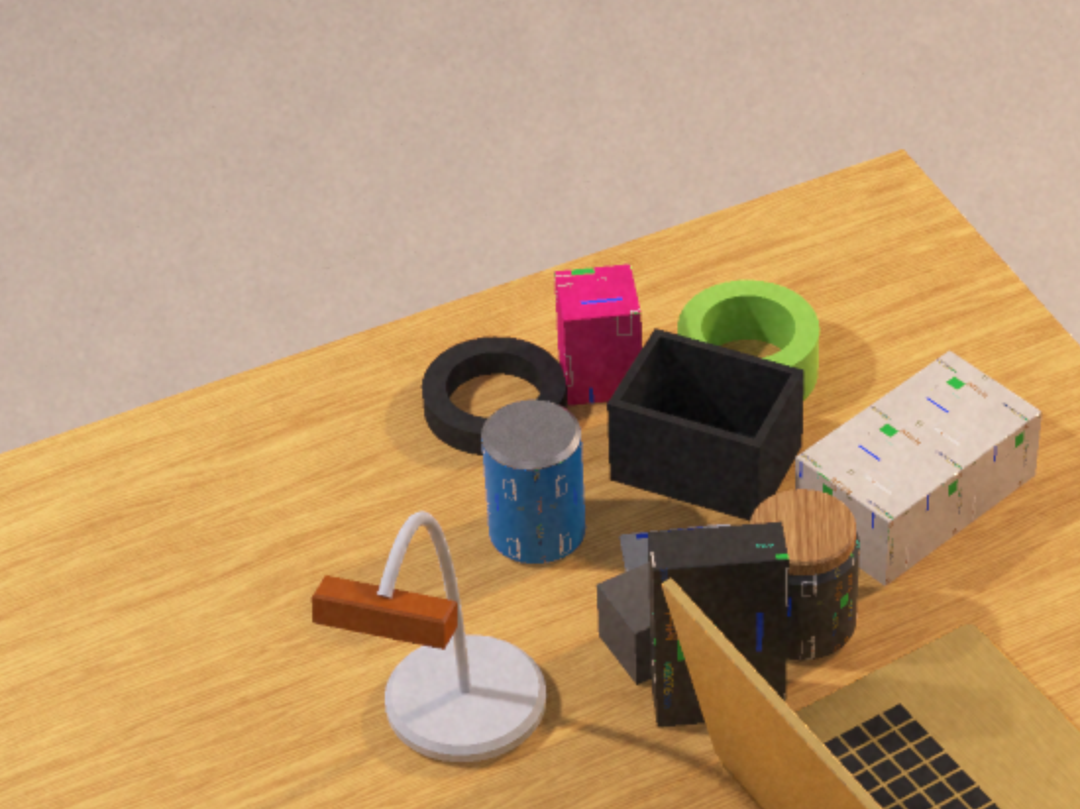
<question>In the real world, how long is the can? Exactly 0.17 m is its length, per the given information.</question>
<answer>0.17 m</answer>
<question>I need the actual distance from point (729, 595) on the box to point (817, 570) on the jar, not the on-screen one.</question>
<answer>0.13 m</answer>
